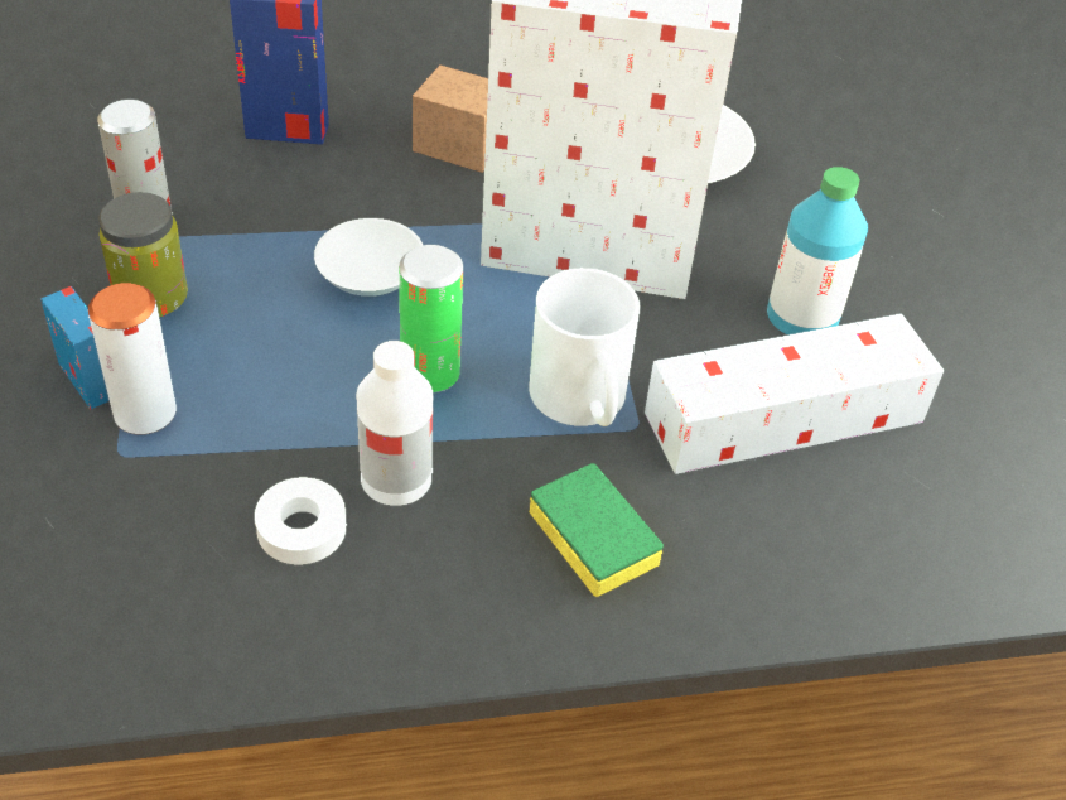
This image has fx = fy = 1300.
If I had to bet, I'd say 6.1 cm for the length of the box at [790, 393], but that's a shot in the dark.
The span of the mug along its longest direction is 13.3 cm.
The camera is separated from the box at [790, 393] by 106.8 cm.
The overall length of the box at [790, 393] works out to 24.5 cm.
